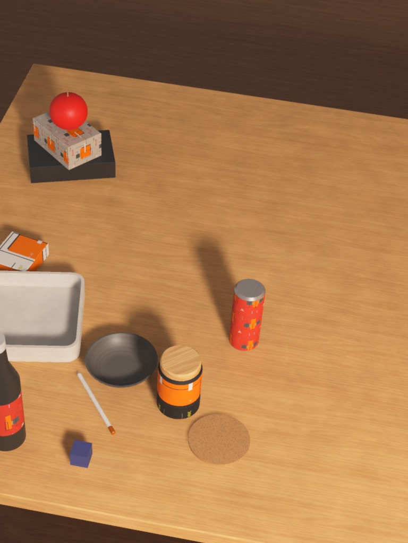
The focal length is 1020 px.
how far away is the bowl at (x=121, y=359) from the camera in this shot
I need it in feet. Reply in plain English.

The bowl at (x=121, y=359) is at a depth of 5.8 ft.

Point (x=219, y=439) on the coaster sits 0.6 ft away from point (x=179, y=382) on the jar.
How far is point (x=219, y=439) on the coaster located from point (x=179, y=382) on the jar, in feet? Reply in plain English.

Taking depth into account, point (x=219, y=439) on the coaster and point (x=179, y=382) on the jar are 0.6 ft apart.

